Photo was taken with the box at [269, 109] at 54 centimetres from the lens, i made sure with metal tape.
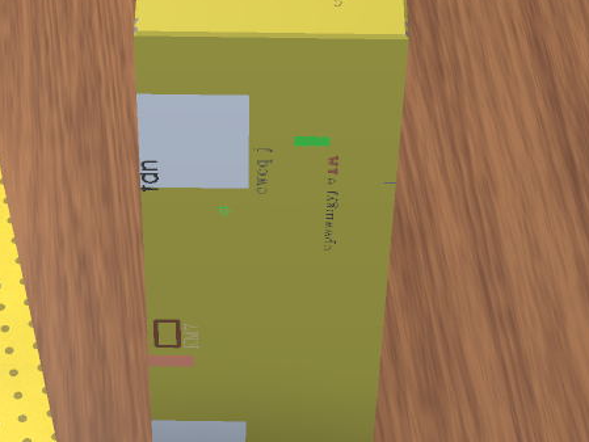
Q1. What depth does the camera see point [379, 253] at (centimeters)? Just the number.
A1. 58.5

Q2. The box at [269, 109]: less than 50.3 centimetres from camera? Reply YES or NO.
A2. NO

